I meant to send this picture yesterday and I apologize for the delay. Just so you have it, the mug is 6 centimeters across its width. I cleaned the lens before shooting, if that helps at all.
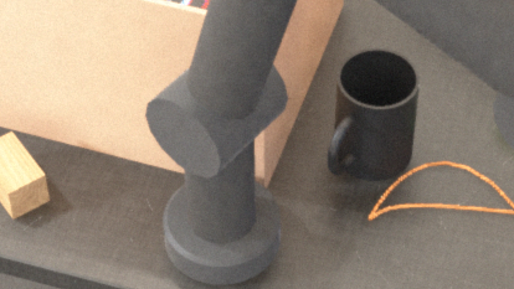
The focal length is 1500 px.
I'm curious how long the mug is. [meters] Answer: 0.1 m
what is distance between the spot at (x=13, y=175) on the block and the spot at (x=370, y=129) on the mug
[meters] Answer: 0.27 m
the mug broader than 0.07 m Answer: Nope
